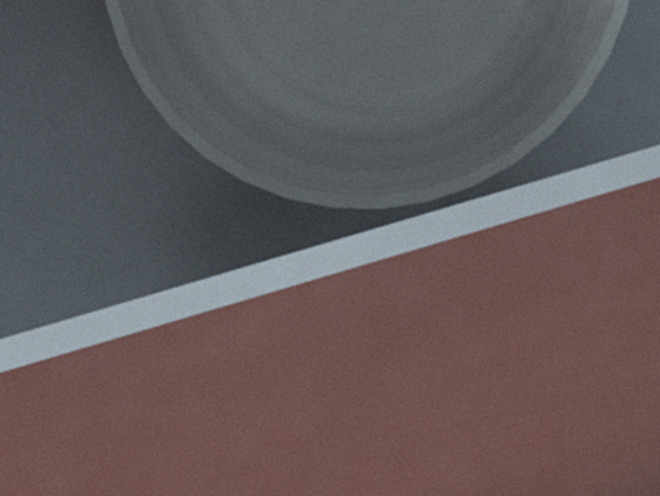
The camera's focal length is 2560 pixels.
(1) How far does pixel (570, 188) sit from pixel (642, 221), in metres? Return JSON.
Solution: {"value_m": 0.022}
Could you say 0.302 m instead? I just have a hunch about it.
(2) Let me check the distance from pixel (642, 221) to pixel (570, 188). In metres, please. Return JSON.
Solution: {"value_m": 0.022}
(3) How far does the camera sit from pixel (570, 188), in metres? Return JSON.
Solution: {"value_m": 0.435}
